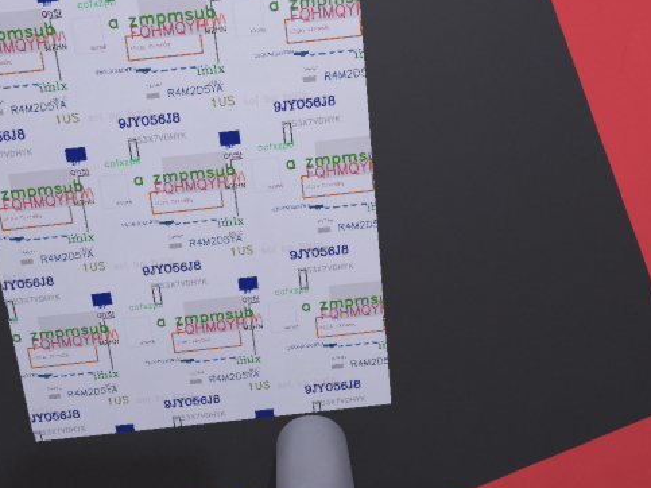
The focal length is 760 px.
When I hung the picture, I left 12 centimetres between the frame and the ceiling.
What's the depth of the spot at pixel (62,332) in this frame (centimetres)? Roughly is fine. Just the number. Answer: 43
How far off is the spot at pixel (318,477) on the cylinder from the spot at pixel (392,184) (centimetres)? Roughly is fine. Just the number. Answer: 16
